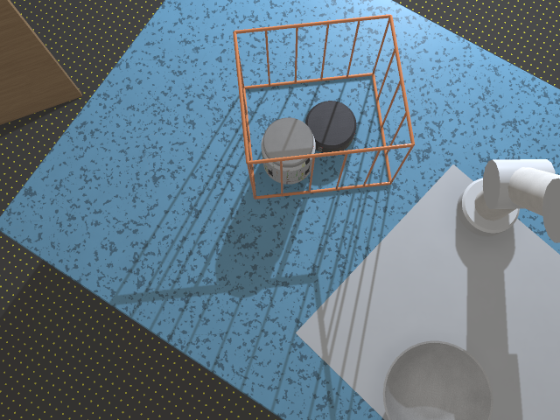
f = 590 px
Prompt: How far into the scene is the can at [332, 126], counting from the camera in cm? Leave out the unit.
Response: 97.2

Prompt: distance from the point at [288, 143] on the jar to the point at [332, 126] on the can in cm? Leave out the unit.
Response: 10.9

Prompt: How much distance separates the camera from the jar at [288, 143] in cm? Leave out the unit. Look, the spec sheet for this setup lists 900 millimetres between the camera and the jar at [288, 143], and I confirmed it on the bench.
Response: 90

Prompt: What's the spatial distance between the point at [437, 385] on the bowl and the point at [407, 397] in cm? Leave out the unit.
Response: 5

